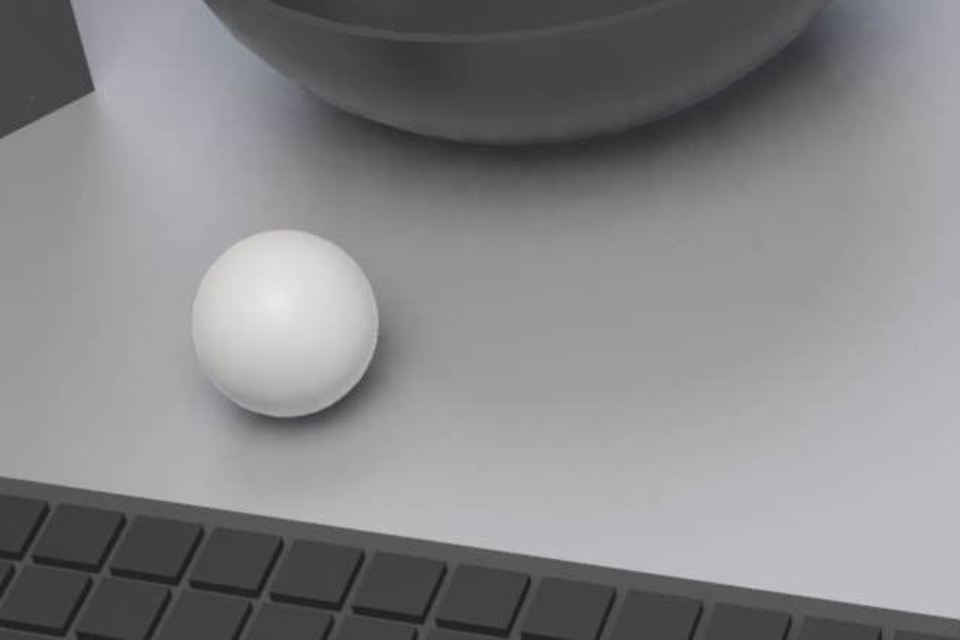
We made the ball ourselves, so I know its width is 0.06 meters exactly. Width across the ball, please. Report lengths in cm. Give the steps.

Real size ≈ 6.0 cm, as given
There's nothing to calculate: the width is 6.0 cm.
